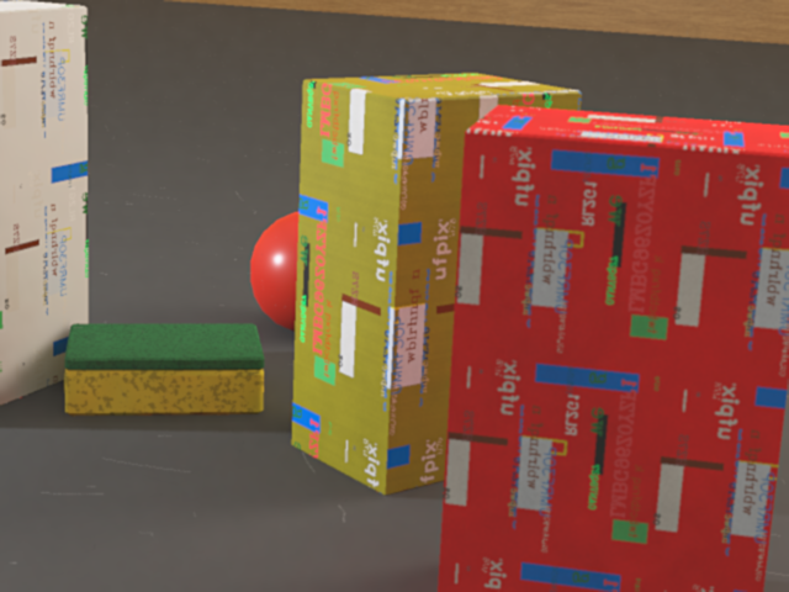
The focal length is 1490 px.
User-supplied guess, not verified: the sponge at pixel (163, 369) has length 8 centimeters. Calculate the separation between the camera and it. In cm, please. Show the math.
Actual size: about 8.5 cm
Endpoints: (65, 369), (261, 369)
Size in pixels = 261 - 65 = 196 px
Depth = focal length * actual size / size in pixels = 1490 * 8.5 / 196 = 64.6 cm
